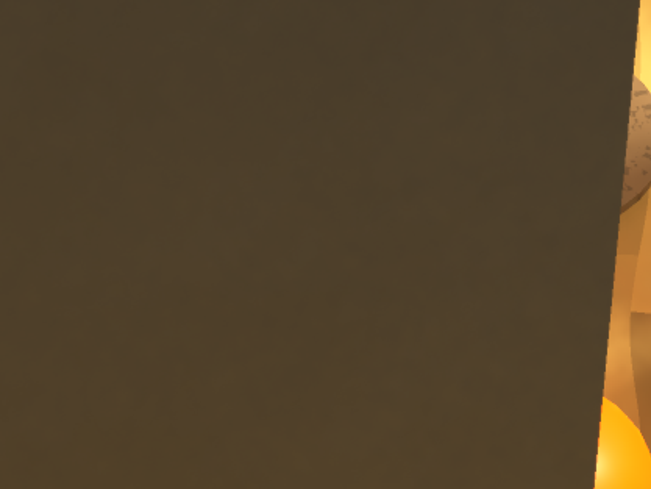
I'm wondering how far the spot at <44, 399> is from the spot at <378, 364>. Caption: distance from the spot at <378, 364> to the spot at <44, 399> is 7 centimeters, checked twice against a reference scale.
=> 7 centimeters.
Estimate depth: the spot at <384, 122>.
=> 52 centimeters.
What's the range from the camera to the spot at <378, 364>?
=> 57 centimeters.
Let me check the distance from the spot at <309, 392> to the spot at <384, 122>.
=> 7 centimeters.
